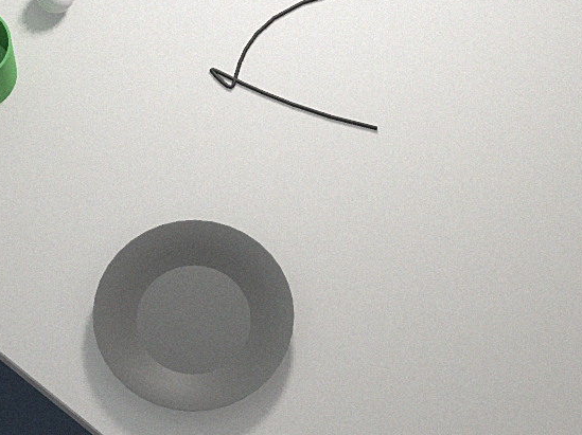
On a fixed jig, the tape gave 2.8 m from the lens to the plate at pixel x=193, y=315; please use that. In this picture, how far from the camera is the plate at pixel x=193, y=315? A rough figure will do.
2.8 m.

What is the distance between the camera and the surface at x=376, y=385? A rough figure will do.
2.8 m.

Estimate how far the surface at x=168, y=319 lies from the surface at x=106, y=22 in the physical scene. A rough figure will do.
0.4 m.

